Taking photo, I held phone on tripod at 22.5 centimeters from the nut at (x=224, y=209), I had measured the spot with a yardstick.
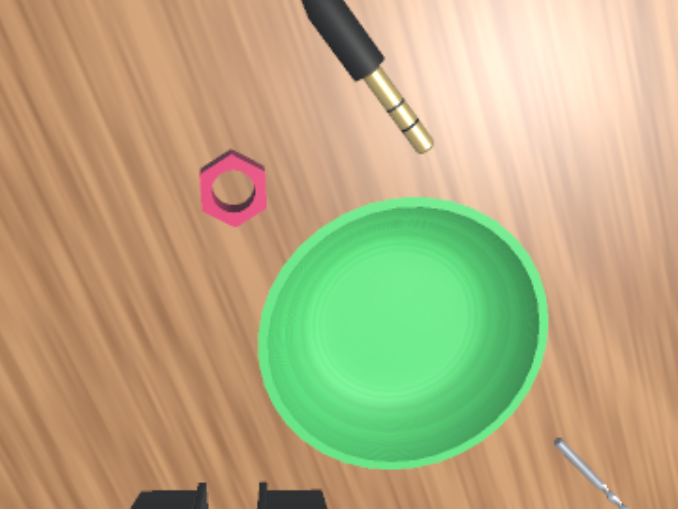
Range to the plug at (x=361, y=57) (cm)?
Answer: Approximately 21.5cm
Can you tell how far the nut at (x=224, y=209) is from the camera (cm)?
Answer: 22.5cm
